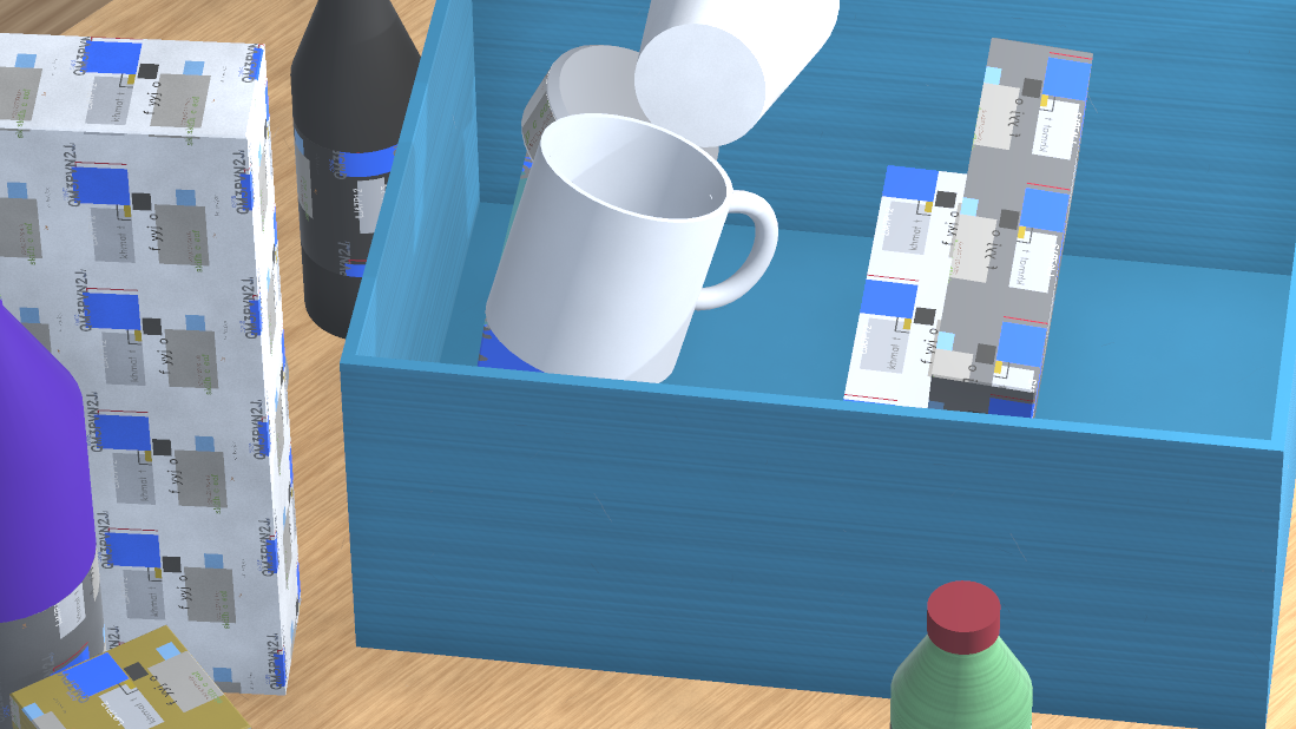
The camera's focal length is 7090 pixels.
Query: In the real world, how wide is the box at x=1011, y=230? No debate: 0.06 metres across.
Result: 0.06 metres
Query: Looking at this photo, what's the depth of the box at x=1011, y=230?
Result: 4.01 metres
